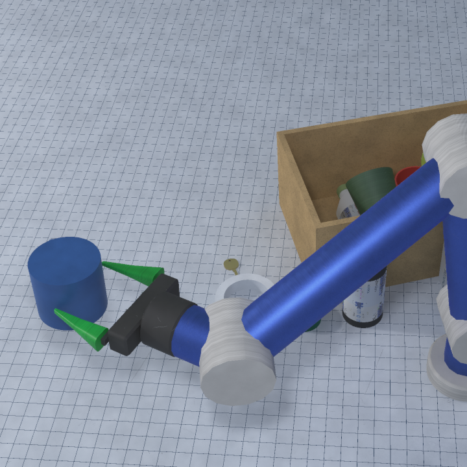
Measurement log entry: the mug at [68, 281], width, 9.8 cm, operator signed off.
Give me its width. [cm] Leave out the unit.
9.8

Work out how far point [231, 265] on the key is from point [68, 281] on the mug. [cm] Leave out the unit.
55.2

